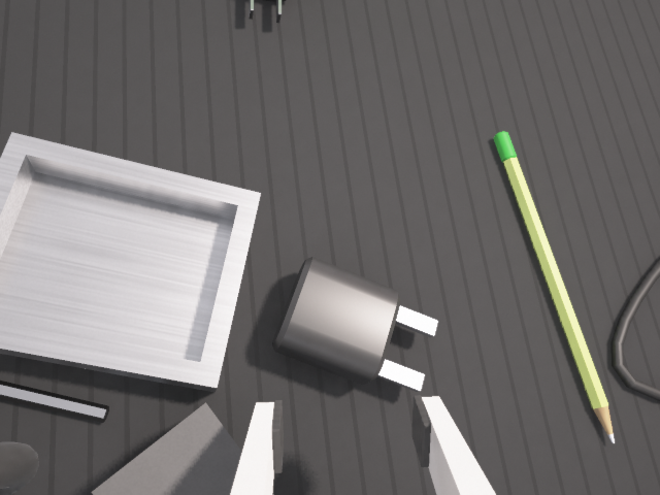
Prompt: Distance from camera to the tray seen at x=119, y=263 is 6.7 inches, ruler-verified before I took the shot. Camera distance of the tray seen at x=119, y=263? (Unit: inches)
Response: 6.7 inches

